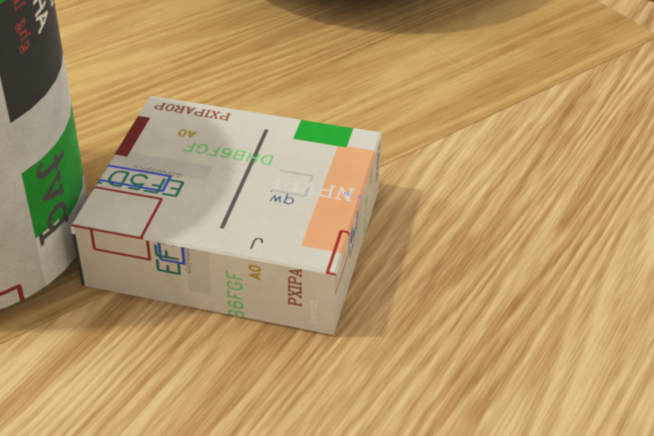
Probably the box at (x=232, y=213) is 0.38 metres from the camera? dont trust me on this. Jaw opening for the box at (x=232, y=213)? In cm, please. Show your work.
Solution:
Distance: about 37.0 cm
Opposite edges: (97, 182), (364, 235)
Size in the image = sqrt((364 - 97)^2 + (235 - 182)^2) = 272 px
Focal length: about 1080 px
Physical size = distance * size in the image / focal length = 37.0 * 272 / 1080 = 9.3 cm
